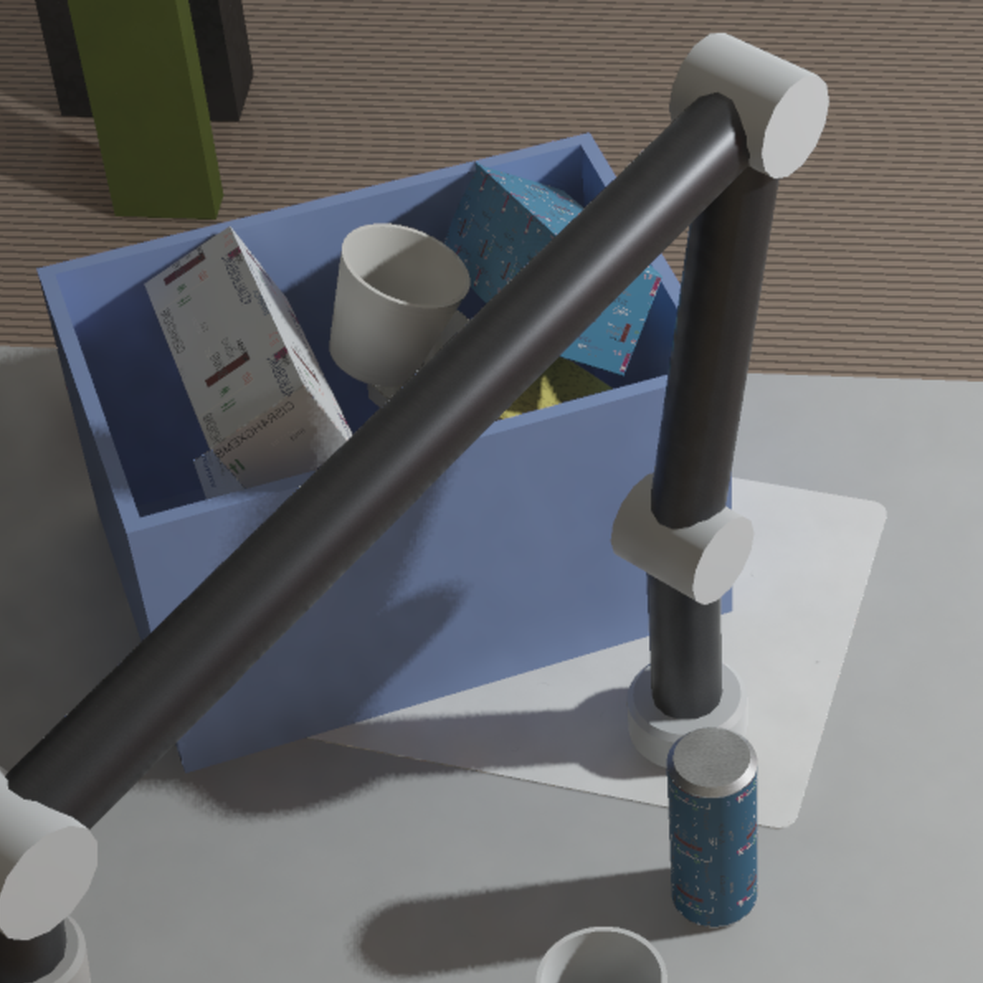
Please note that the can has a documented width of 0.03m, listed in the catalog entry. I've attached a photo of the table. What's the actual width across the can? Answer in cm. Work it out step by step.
Real span ≈ 3.0 cm, as given
So the width is 3.0 cm.
